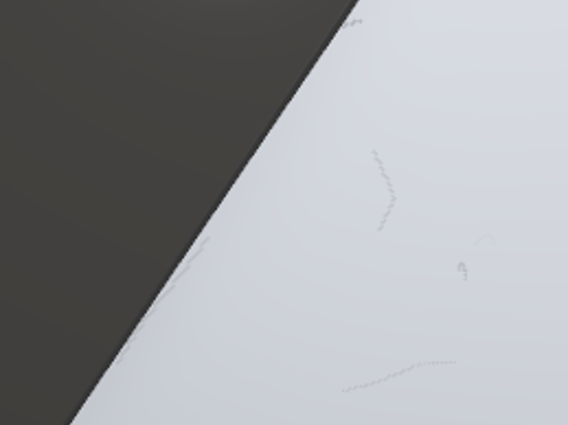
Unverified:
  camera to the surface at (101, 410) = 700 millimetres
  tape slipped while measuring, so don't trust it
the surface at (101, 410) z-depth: 201 millimetres.
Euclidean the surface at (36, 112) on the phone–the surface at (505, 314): 112 millimetres.
